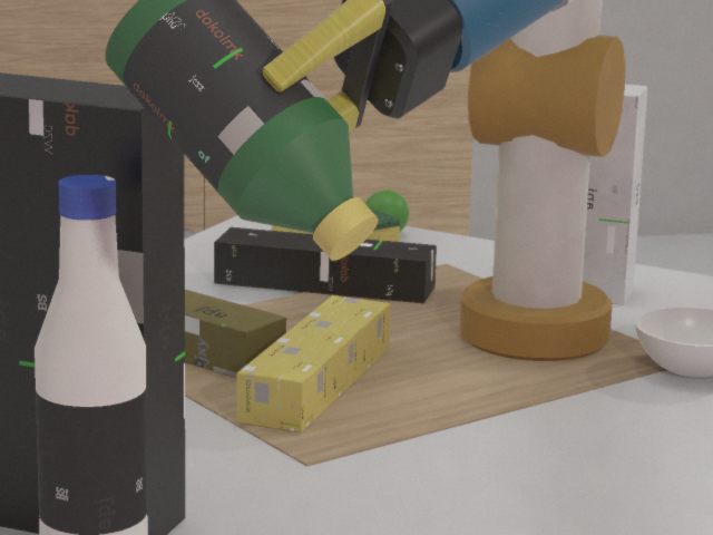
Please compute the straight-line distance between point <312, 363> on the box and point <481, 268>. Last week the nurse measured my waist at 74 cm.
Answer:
Straight line: 38.5 cm.
